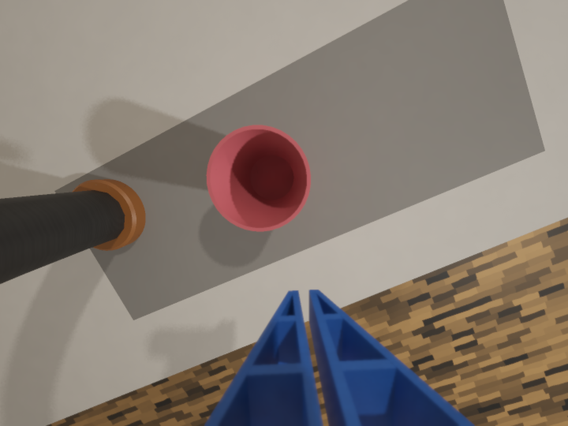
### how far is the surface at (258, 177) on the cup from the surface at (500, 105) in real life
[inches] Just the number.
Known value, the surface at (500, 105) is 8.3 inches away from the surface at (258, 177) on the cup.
8.3

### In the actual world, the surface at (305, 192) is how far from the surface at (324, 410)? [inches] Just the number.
50

